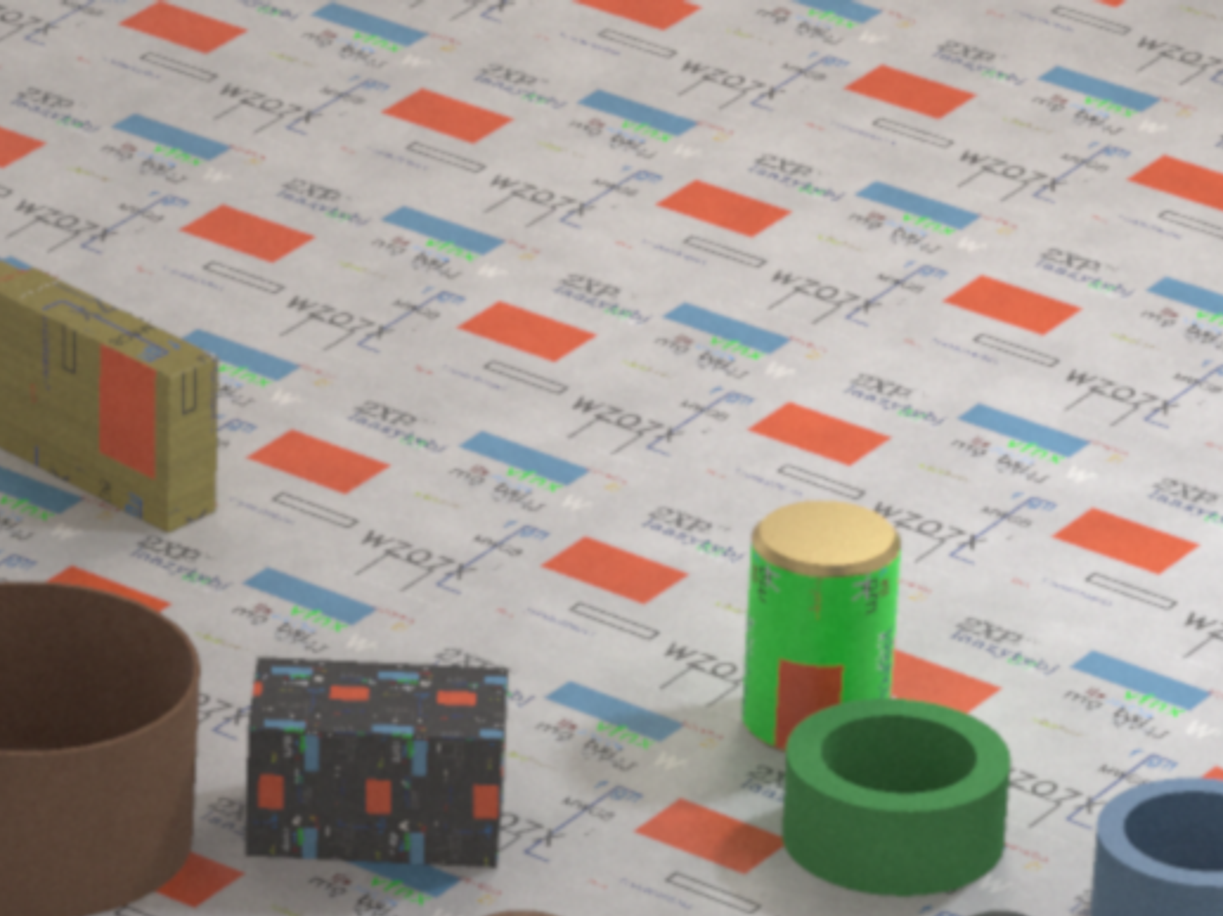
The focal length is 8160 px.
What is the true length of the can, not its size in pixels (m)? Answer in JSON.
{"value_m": 0.1}
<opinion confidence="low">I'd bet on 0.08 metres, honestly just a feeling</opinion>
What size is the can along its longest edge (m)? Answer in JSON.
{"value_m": 0.1}
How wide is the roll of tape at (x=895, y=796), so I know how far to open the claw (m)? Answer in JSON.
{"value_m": 0.11}
